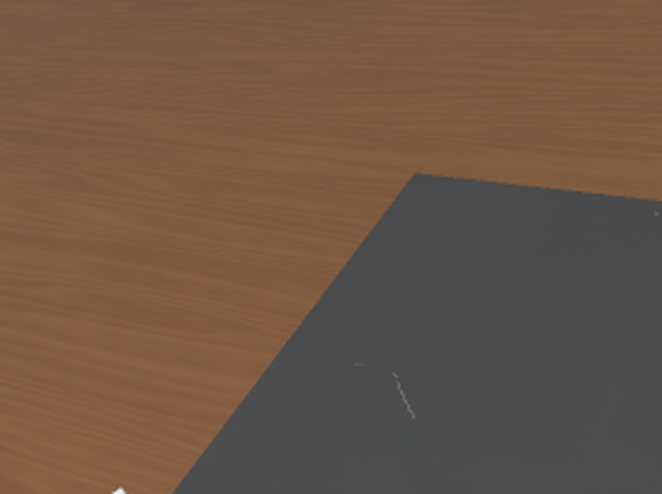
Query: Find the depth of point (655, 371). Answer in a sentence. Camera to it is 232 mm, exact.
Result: The distance from the camera to point (655, 371) is 232 mm.
